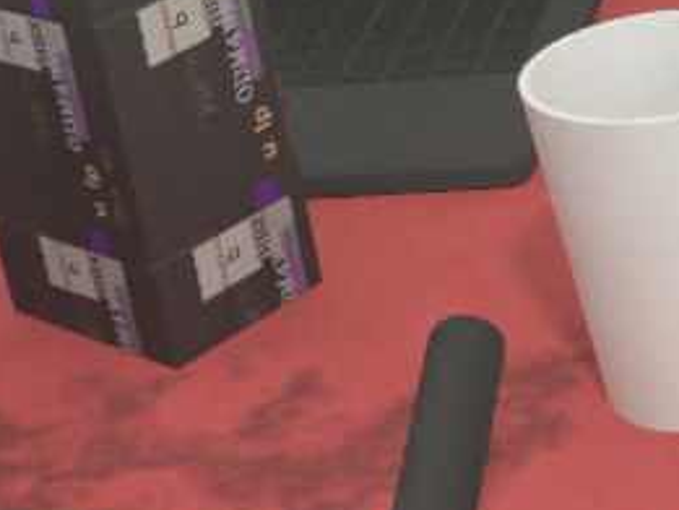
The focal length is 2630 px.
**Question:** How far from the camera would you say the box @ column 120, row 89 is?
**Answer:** Depth: 845 mm.

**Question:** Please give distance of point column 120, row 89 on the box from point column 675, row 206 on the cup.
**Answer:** Around 195 mm.

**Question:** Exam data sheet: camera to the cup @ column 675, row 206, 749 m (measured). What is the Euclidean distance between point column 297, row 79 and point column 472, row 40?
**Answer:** My estimate is 72 mm.

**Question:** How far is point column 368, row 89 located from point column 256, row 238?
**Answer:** approx 162 mm

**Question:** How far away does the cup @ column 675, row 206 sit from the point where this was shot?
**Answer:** That 749 m doesn't fit this picture. I'd estimate 749 mm.

